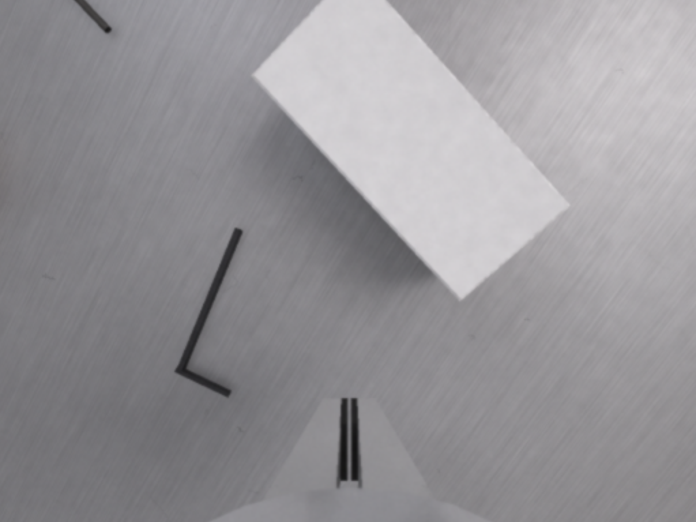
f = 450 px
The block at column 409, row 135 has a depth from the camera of 124 millimetres.
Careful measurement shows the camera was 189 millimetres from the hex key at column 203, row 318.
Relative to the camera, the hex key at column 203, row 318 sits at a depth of 189 millimetres.
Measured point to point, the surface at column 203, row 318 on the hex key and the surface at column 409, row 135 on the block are 115 millimetres apart.
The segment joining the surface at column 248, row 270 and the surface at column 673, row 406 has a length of 181 millimetres.
